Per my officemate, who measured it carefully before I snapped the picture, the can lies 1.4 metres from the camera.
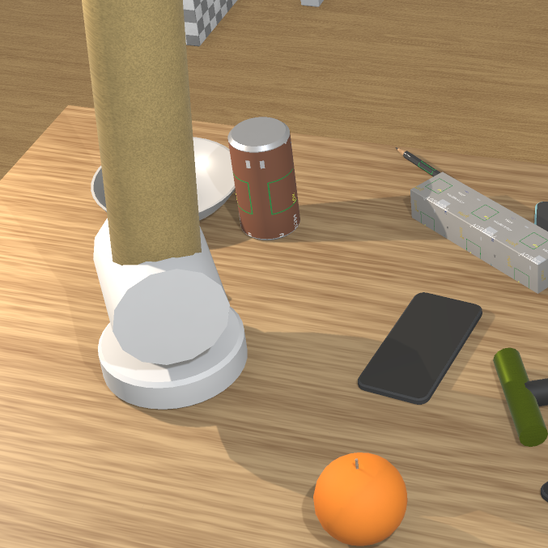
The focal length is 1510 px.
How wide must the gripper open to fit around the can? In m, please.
0.06 metres

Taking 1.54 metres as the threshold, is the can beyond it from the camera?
No

